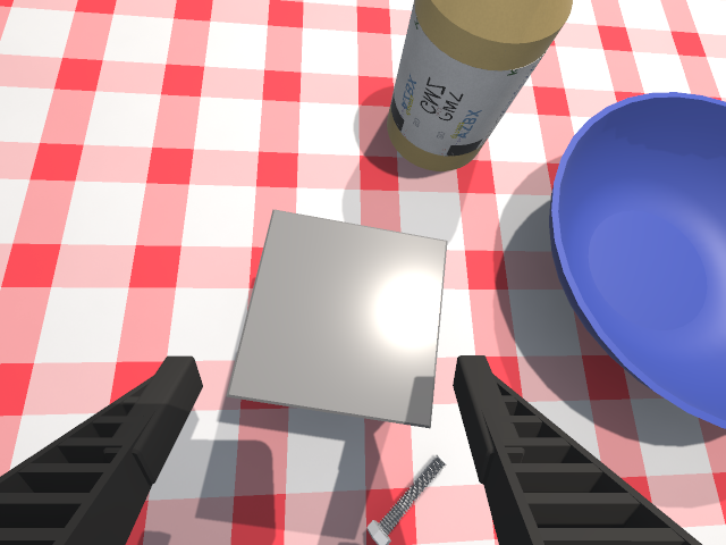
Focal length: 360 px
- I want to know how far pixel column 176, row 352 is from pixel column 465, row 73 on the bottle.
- The straight-line distance between pixel column 465, row 73 on the bottle and pixel column 176, row 352 is 17.1 cm.
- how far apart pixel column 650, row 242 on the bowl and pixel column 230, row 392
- The direct distance between pixel column 650, row 242 on the bowl and pixel column 230, row 392 works out to 22.6 cm.
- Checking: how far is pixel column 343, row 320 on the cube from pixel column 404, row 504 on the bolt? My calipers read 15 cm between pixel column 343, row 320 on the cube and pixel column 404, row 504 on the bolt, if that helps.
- The direct distance between pixel column 343, row 320 on the cube and pixel column 404, row 504 on the bolt works out to 15 cm.
